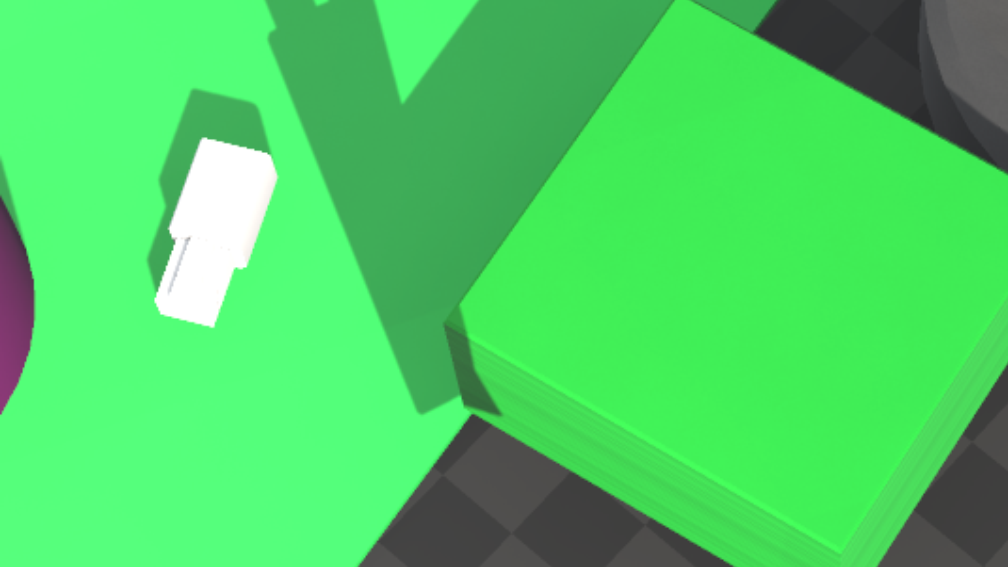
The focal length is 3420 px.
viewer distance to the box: 25.8 inches
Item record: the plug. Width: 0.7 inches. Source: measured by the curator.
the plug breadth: 0.7 inches
